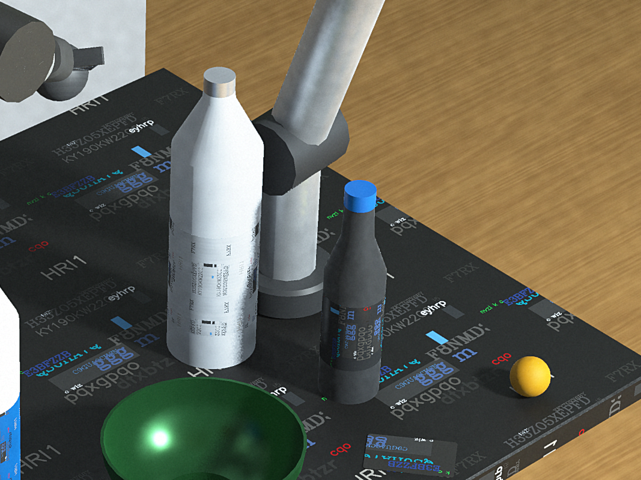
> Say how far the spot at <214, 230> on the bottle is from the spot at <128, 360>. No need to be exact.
0.2 m
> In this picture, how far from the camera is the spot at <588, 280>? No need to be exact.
4.7 m
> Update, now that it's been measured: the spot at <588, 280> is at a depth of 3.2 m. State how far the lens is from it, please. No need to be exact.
3.2 m
